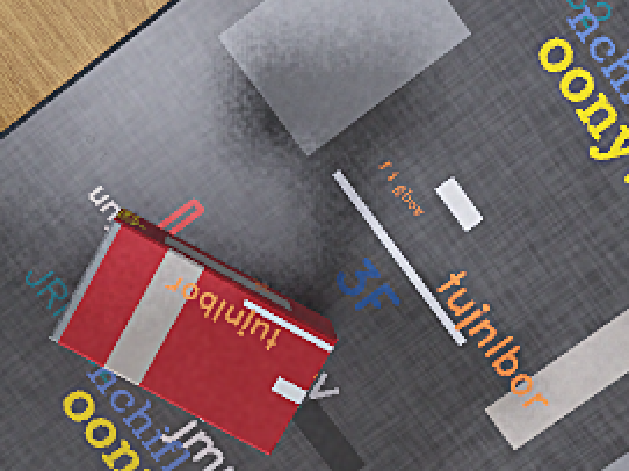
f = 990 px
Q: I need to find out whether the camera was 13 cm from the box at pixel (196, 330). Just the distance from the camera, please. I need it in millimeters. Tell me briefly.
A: 271 mm.
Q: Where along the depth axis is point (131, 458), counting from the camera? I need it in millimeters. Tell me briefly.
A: 300 mm, roughly.
